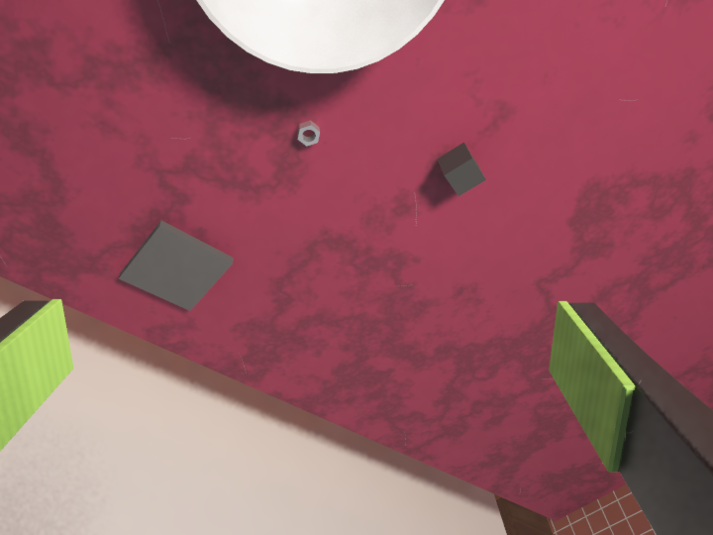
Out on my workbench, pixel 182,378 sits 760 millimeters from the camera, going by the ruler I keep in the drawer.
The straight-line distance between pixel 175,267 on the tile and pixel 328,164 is 167 millimeters.
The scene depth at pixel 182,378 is 760 millimeters.
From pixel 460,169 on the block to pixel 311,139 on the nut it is 123 millimeters.
